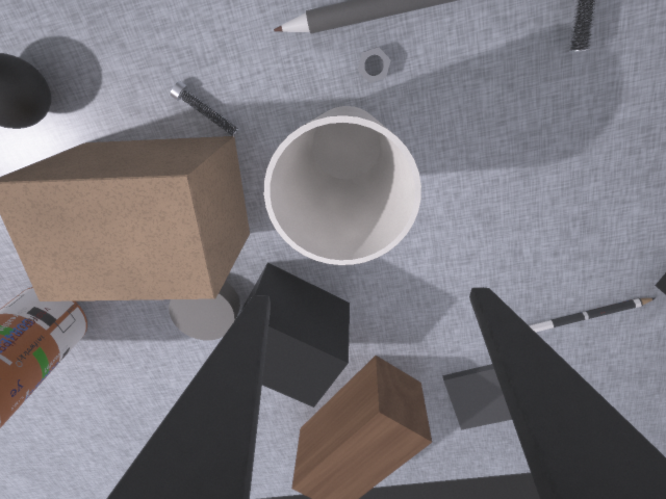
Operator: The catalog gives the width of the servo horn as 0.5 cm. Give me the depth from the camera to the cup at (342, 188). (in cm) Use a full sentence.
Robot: Seen from the camera, the cup at (342, 188) lies at a depth of 30 cm.
